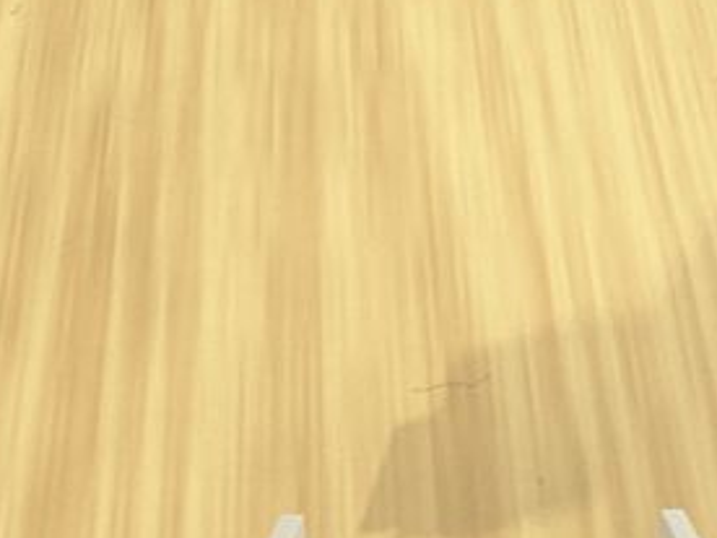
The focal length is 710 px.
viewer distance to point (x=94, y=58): 17.1 centimetres
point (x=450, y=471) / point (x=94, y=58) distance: 12 centimetres
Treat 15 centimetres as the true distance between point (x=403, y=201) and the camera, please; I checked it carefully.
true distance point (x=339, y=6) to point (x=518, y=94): 4.9 centimetres
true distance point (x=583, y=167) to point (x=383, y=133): 4.4 centimetres
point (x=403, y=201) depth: 15 centimetres
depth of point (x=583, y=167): 14.7 centimetres
